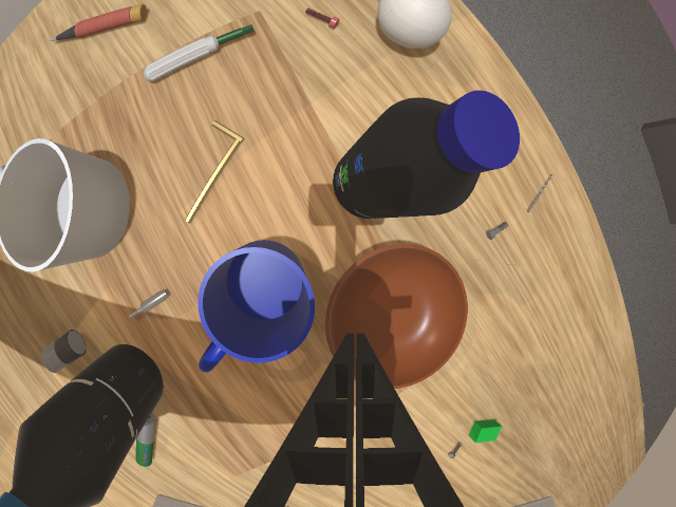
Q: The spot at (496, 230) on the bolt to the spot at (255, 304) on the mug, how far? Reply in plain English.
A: Somewhere around 23.3 centimeters.
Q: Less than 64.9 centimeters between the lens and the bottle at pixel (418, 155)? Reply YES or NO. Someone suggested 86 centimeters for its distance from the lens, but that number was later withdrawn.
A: YES
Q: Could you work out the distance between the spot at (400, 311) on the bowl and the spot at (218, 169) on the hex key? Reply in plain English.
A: Looks like 19.6 centimeters.
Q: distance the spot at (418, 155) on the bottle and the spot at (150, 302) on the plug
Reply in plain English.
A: About 23.3 centimeters apart.
